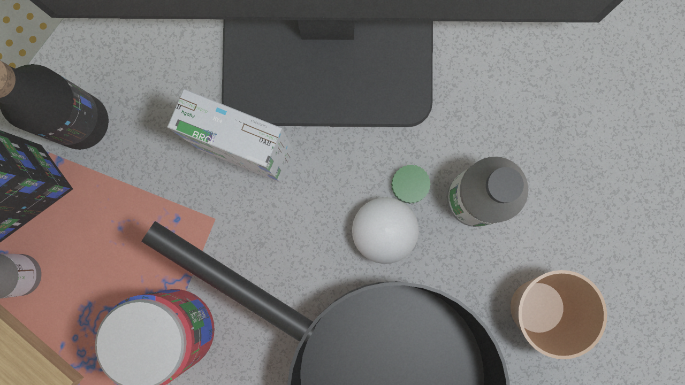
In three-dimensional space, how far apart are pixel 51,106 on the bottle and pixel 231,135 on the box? 16.3 centimetres
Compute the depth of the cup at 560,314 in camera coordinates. 87.7 centimetres
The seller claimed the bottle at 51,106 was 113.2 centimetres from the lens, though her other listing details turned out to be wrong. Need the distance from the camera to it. 74.7 centimetres
